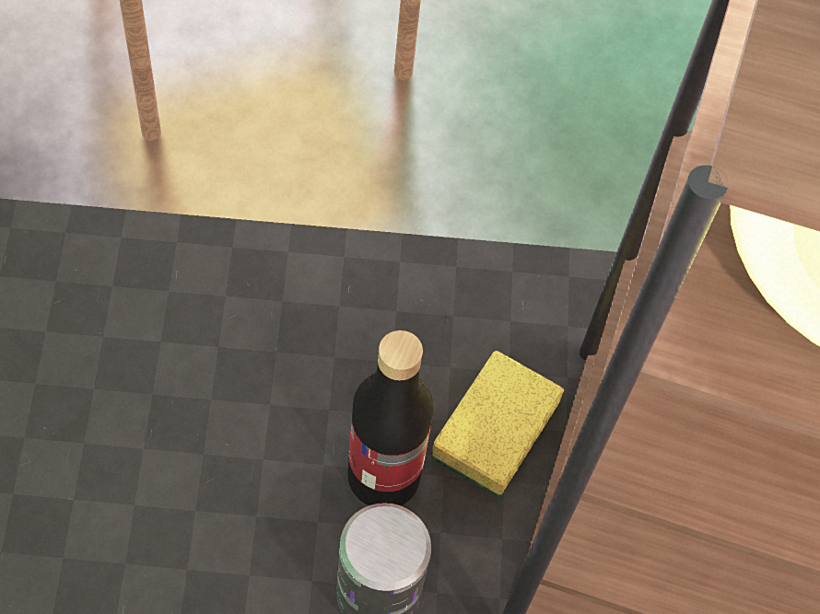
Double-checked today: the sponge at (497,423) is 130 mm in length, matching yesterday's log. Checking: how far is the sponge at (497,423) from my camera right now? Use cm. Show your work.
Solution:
Real span ≈ 13.0 cm (as stated)
Endpoints: (463, 476), (530, 369)
Apparent span = √((530 - 463)² + (476 - 369)²) = 126 px
Focal length ≈ 1470 px
Distance from the camera = focal length × real span / apparent span = 1470 × 13.0 / 126 = 151.7 cm
